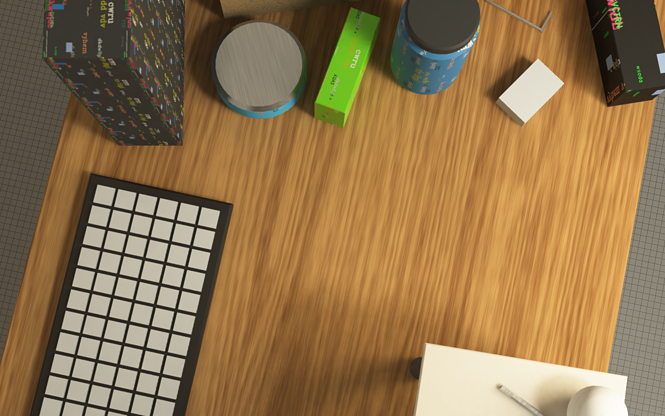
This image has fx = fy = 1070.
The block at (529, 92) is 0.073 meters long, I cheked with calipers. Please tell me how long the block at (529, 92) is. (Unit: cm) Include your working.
Actual size = 7.3 cm (as stated)
No estimate is needed, so the answer is 7.3 cm.
